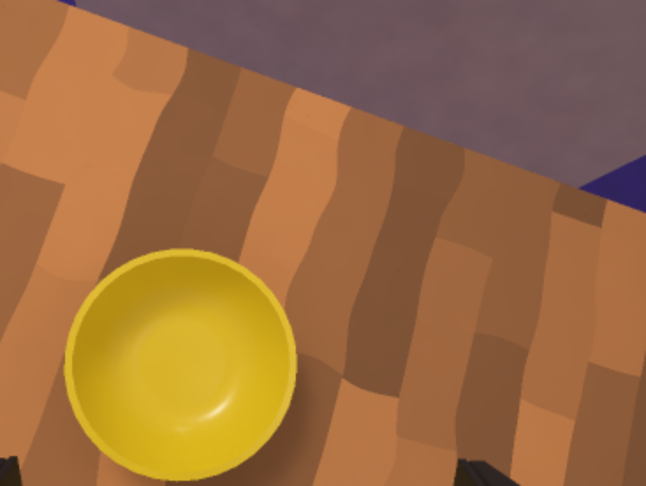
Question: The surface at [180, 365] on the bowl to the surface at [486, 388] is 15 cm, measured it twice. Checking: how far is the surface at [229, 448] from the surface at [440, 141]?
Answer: It comes to 19 cm.

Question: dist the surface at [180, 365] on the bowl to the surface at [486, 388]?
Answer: According to the information above, 15 cm.

